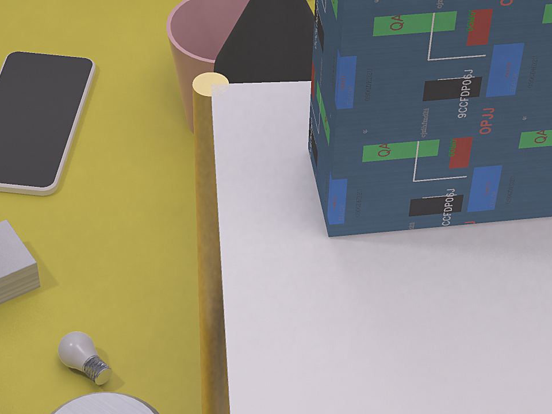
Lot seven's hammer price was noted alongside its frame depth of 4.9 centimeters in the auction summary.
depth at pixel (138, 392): 94.6 centimeters
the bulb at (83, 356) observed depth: 94.1 centimeters
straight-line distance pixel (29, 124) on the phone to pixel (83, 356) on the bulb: 23.9 centimeters
